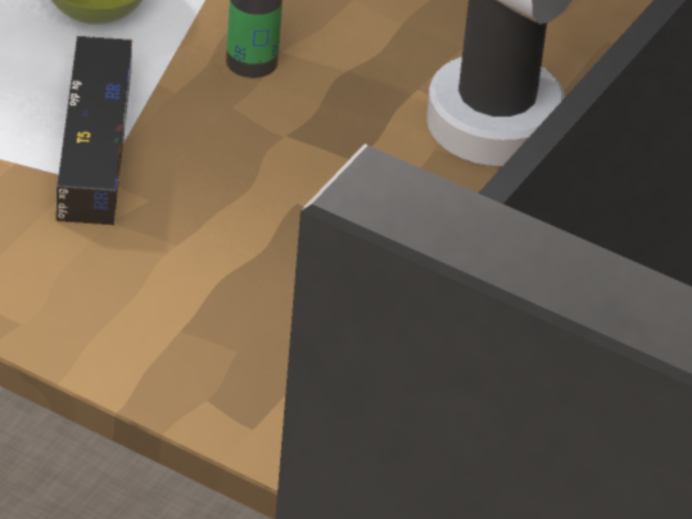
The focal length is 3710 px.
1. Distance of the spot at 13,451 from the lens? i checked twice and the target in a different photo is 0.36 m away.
around 3.68 m
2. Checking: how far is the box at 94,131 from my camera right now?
around 2.87 m
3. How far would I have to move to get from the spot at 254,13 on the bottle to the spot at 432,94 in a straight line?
around 0.15 m
